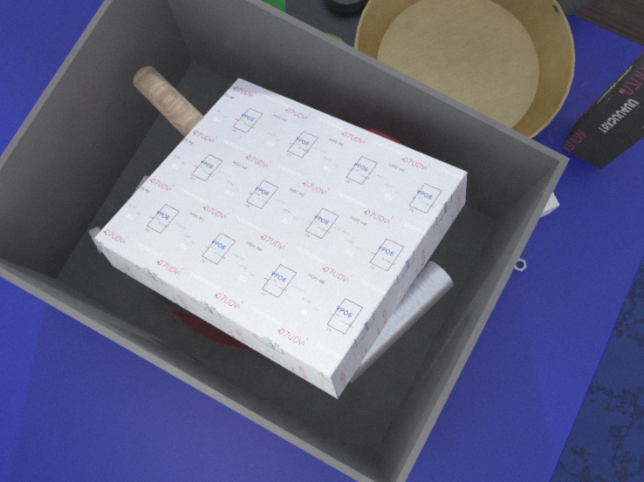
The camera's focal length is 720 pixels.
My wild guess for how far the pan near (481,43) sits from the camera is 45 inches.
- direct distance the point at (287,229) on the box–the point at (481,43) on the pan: 16 inches.
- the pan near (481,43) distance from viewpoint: 32 inches.
